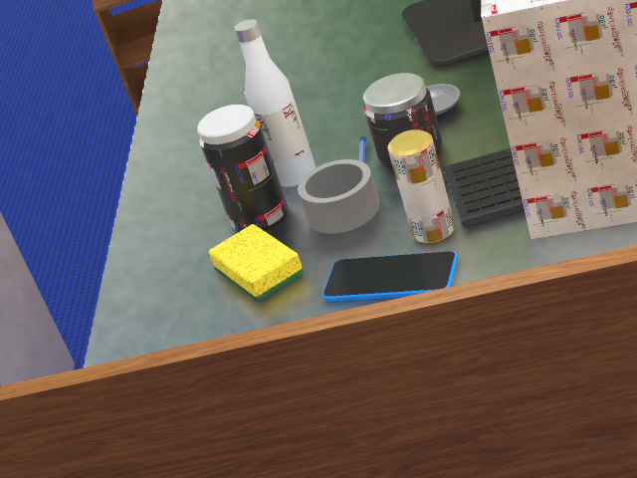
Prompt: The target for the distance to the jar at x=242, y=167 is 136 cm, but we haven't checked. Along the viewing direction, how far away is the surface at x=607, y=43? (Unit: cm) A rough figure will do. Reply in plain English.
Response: The surface at x=607, y=43 is at a depth of 140 cm.

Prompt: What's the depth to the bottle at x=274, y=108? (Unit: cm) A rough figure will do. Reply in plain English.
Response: The distance between the lens and the bottle at x=274, y=108 is 173 cm.

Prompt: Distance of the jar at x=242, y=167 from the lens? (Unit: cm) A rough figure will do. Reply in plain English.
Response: The range from the camera to the jar at x=242, y=167 is 167 cm.

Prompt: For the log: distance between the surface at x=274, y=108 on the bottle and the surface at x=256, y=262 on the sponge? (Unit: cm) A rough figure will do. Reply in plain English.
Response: The Euclidean distance from the surface at x=274, y=108 on the bottle to the surface at x=256, y=262 on the sponge measures 23 cm.

